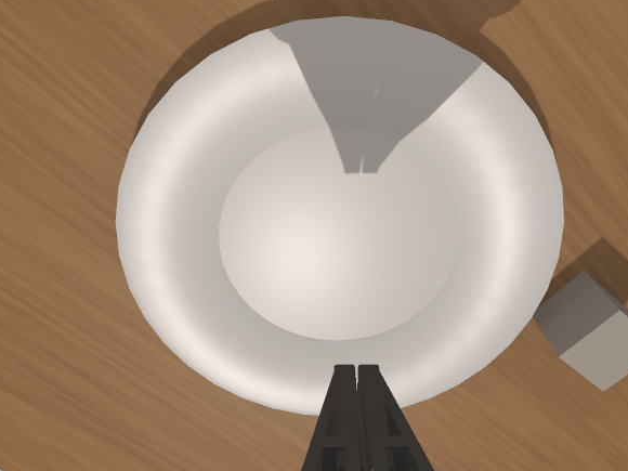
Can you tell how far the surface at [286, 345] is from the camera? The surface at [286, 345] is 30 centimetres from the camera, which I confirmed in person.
30 centimetres.
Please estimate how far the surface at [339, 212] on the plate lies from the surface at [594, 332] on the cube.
14.8 centimetres
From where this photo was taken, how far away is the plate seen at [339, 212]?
26.3 centimetres.
